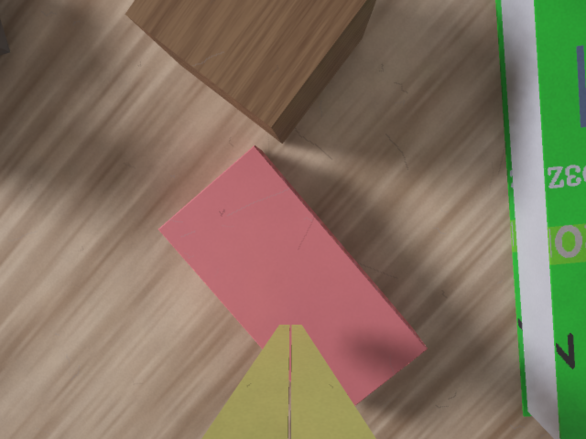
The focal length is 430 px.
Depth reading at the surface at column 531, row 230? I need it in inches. 5.8
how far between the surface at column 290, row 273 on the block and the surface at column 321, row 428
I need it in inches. 2.5
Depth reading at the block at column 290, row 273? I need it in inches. 5.6
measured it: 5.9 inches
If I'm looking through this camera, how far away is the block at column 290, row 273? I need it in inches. 5.9
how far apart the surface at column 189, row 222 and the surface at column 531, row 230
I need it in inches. 4.8
